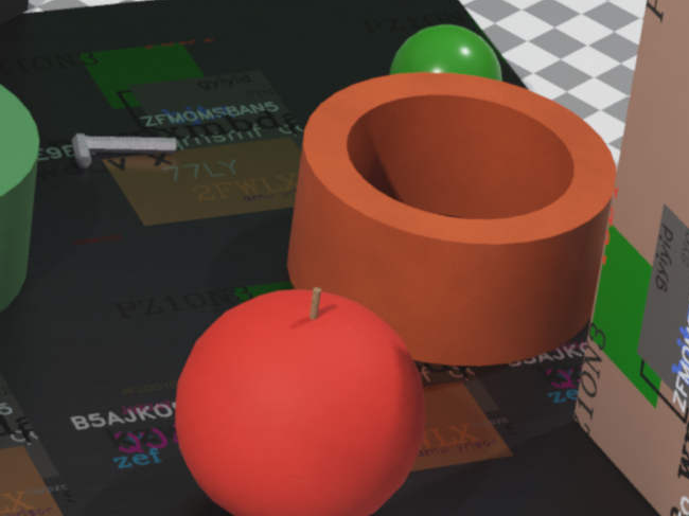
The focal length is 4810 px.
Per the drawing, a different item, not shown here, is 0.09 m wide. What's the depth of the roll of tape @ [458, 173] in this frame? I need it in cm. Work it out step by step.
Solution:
Actual size ≈ 10.2 cm
Edges: (296, 197), (603, 241)
Size in the image = √((603 - 296)² + (241 - 197)²) = 310 px
Distance from the camera = focal length · actual size / size in the image = 4810 · 10.2 / 310 = 158.3 cm
